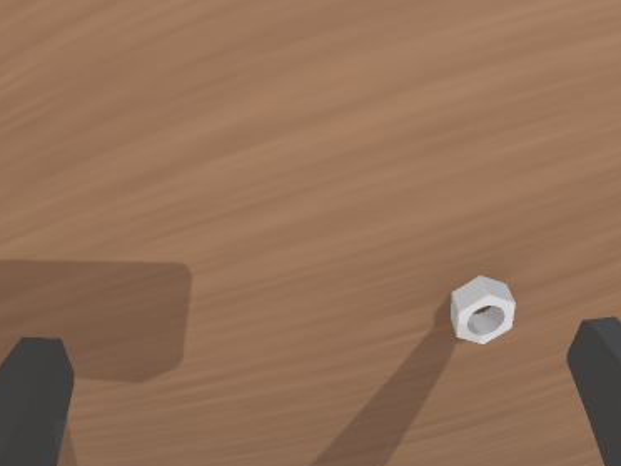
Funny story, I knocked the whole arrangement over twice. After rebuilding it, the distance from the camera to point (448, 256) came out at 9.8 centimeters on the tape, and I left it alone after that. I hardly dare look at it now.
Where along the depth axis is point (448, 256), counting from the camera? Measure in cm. 9.8 centimeters
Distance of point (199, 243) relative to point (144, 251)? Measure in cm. 1.1 centimeters
